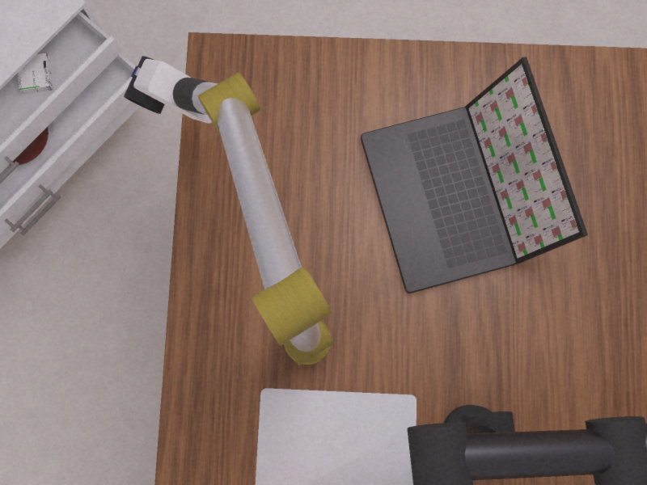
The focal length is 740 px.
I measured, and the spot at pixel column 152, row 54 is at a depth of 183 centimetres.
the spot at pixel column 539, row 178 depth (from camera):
102 centimetres
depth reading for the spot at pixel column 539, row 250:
105 centimetres
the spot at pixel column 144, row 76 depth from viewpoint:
96 centimetres
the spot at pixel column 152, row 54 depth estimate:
183 centimetres
